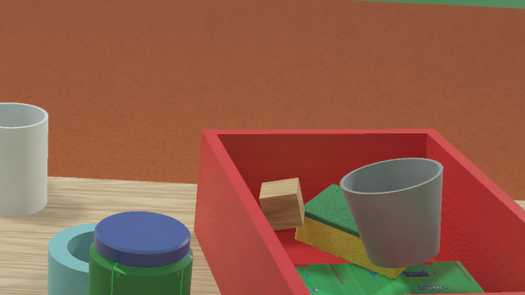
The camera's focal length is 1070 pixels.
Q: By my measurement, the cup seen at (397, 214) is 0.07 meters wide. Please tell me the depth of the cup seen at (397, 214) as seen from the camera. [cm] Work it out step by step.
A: Real span = 7.0 cm (from the question)
Edges: (350, 212), (440, 212)
Span in the image = 440 - 350 = 90 px
Depth = focal length * real span / span in the image = 1070 * 7.0 / 90 = 83.2 cm
